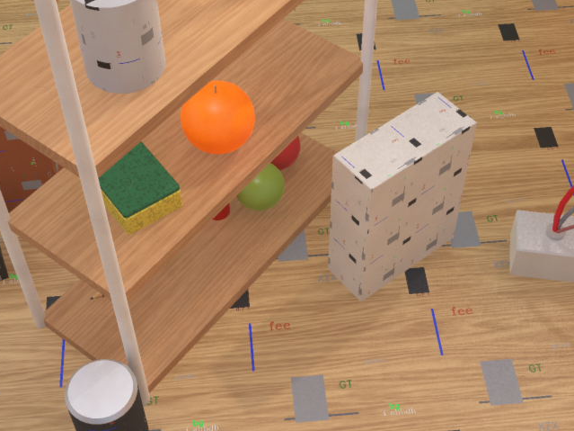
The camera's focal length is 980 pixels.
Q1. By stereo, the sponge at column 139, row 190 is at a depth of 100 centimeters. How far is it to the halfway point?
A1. That would be 50 centimeters.

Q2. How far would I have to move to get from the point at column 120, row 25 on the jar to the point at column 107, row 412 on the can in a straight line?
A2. Between the point at column 120, row 25 on the jar and the point at column 107, row 412 on the can, the distance is 40 centimeters.

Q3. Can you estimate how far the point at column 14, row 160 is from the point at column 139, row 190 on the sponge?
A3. Between the point at column 139, row 190 on the sponge and the point at column 14, row 160, the distance is 25.8 centimeters.

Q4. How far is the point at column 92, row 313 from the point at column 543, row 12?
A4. A straight line from the point at column 92, row 313 to the point at column 543, row 12 would be 84.7 centimeters long.

